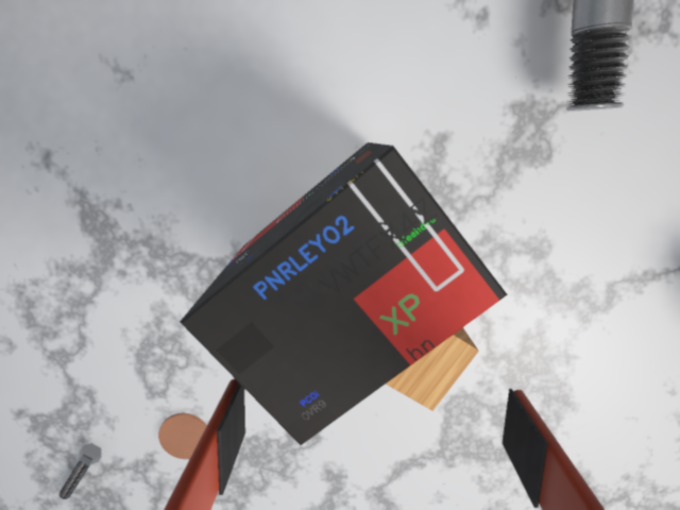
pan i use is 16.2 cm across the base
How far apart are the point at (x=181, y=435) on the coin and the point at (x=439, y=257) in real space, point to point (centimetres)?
18 centimeters
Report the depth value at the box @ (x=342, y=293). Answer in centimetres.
12 centimeters
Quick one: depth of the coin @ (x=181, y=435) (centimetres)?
23.2 centimeters
